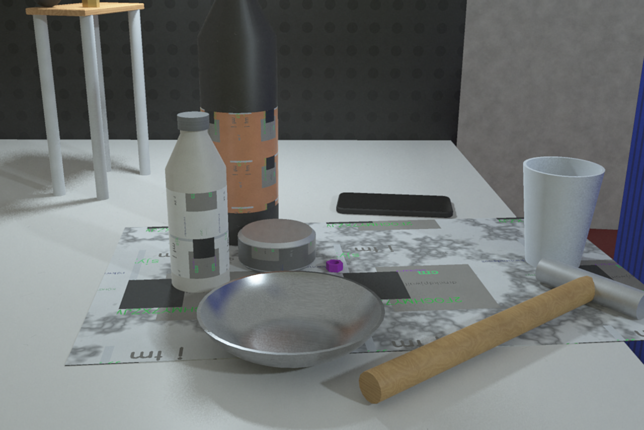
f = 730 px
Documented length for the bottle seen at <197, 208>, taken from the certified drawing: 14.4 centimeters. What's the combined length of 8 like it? 115.2 centimeters.
